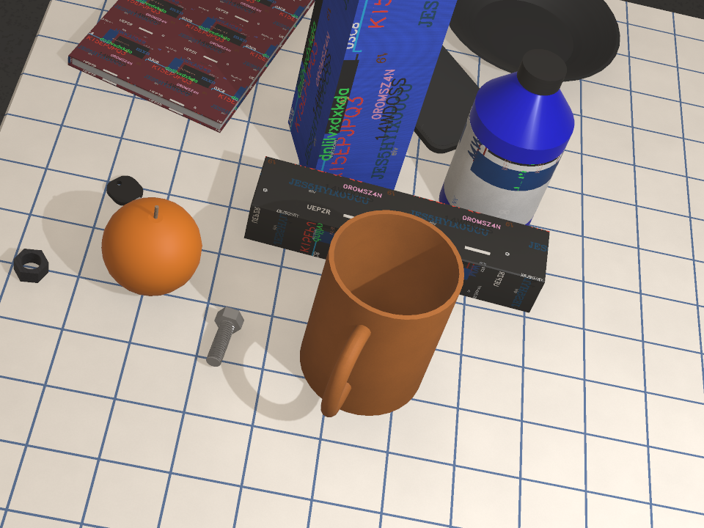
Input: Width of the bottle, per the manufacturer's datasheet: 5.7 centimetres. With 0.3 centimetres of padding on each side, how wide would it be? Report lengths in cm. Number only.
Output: 6.3
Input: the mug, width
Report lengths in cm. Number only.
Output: 6.5
